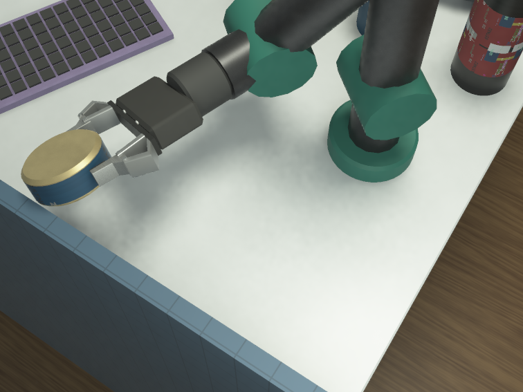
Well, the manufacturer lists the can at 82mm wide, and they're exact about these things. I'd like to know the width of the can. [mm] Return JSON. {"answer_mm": 82}
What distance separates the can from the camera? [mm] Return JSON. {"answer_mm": 683}
